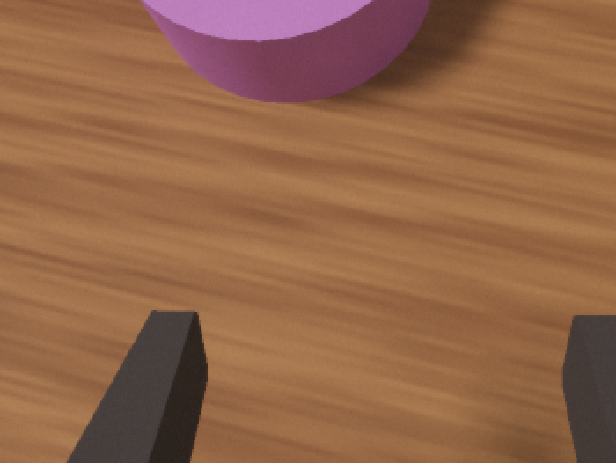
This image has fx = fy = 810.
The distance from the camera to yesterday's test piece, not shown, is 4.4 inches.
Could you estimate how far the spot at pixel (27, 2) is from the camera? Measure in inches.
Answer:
12.1 inches
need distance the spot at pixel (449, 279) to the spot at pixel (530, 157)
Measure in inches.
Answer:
1.9 inches
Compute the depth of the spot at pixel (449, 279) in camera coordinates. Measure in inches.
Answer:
10.2 inches
